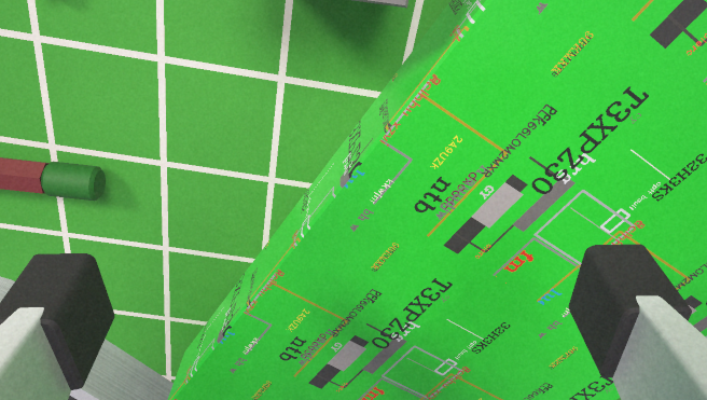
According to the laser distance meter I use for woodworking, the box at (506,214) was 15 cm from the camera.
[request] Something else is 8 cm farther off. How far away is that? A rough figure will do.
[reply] 23 cm
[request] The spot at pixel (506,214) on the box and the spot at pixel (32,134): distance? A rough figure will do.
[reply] Approx. 14 cm
